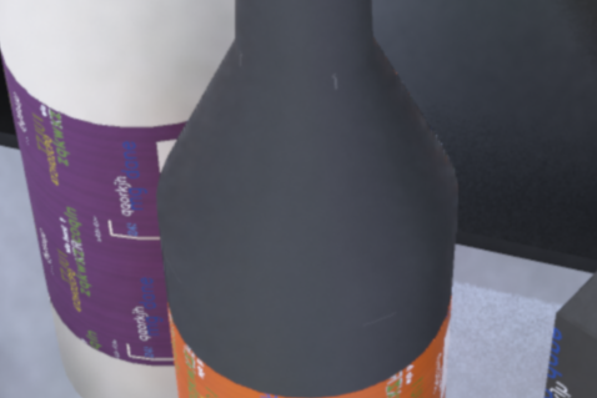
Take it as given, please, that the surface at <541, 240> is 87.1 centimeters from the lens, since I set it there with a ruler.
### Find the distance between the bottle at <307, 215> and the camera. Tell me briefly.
The depth is 54.2 centimeters.

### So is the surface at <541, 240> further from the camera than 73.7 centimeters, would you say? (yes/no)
yes

